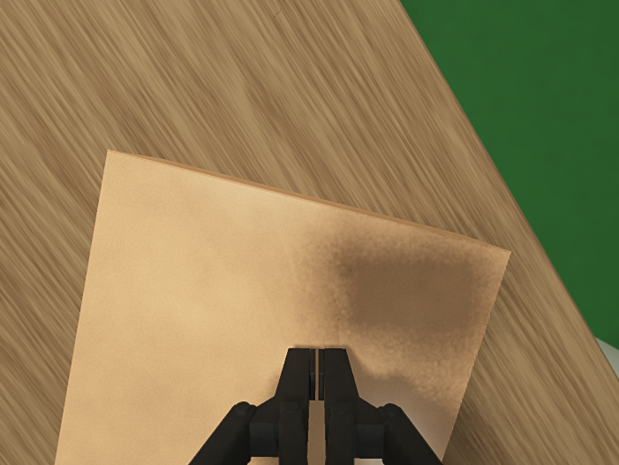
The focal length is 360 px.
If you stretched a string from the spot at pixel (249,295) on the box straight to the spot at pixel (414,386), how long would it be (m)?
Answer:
0.086 m.
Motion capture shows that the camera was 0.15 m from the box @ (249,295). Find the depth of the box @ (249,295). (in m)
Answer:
0.15 m.
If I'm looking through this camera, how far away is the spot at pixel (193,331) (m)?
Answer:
0.153 m.
